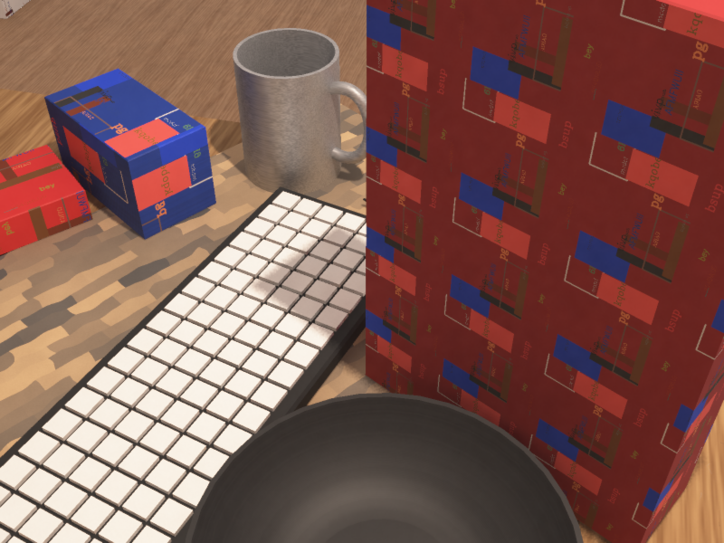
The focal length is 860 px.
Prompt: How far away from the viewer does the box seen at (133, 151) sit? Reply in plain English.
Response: The depth of the box seen at (133, 151) is 61.8 centimetres.

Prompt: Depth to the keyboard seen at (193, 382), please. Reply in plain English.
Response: Relative to the camera, the keyboard seen at (193, 382) sits at a depth of 53.3 centimetres.

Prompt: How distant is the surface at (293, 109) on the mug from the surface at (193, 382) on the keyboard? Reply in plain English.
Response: The straight-line distance between the surface at (193, 382) on the keyboard and the surface at (293, 109) on the mug is 22.9 centimetres.

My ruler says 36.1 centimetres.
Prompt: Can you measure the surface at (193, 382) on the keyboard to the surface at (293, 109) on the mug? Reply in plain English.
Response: Taking depth into account, the surface at (193, 382) on the keyboard and the surface at (293, 109) on the mug are 36.1 centimetres apart.

